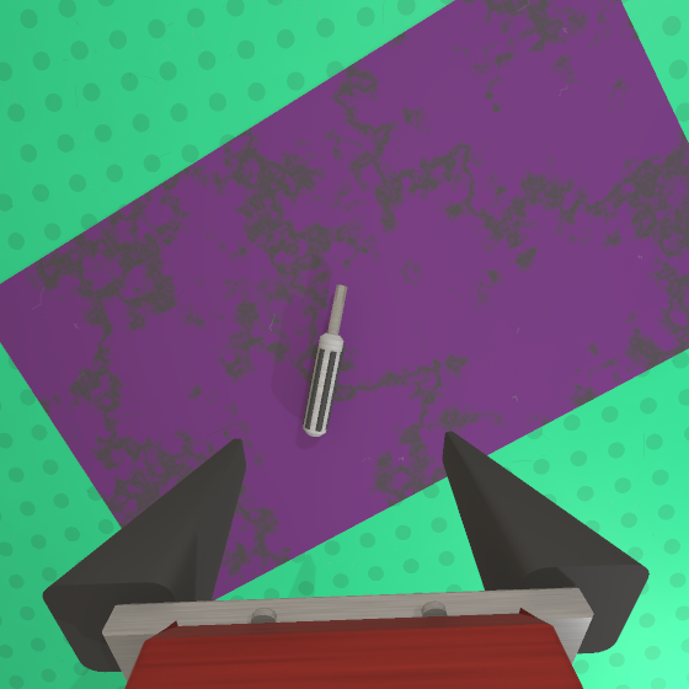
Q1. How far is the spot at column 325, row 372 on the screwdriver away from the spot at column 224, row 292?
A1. about 8.6 centimetres

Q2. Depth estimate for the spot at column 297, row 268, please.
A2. about 23.8 centimetres

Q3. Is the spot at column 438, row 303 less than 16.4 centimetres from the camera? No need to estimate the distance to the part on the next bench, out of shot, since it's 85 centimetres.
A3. nope

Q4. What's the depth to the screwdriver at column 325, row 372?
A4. about 22.8 centimetres

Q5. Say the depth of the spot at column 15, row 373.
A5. about 24.9 centimetres

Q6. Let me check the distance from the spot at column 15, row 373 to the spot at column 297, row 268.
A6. about 20.7 centimetres

